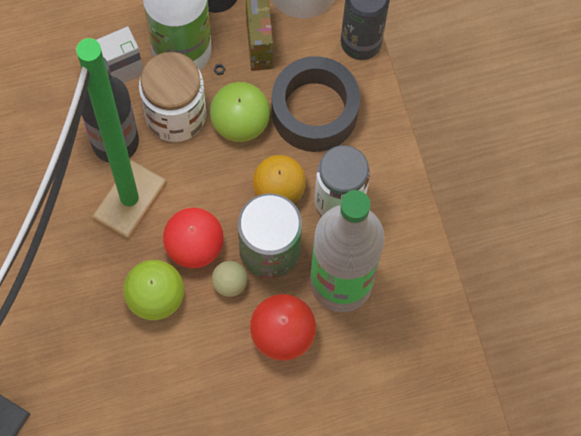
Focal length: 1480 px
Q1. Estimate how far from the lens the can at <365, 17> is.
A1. 1.76 metres

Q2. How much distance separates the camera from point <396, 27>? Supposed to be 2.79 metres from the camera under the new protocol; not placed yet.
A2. 2.87 metres

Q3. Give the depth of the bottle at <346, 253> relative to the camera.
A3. 1.59 metres

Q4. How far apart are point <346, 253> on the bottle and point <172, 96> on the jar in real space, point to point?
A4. 0.31 metres

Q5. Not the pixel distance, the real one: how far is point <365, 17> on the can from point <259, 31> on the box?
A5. 0.13 metres

